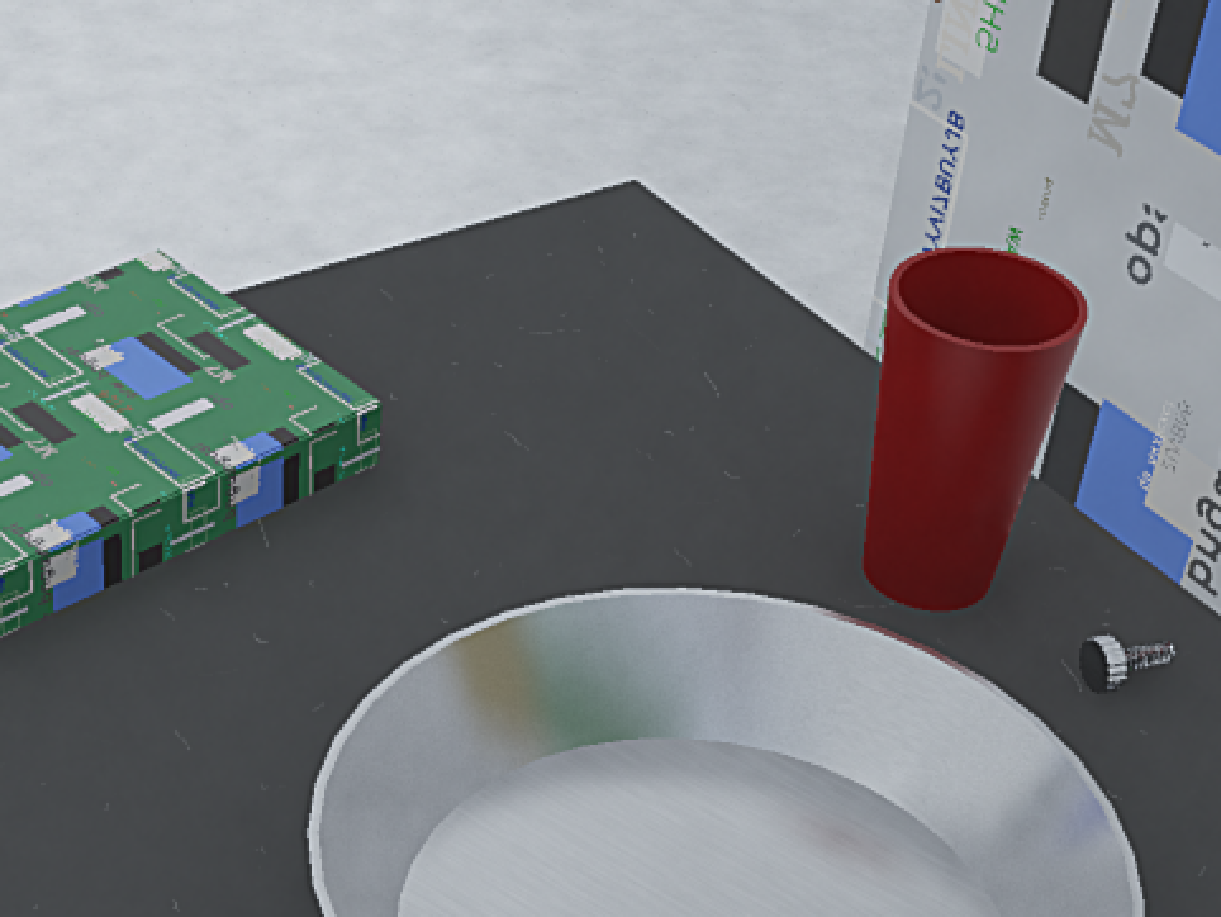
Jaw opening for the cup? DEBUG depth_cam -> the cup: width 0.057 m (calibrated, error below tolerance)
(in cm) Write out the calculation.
Actual size = 5.7 cm, as given
No estimate is needed, so the answer is 5.7 cm.
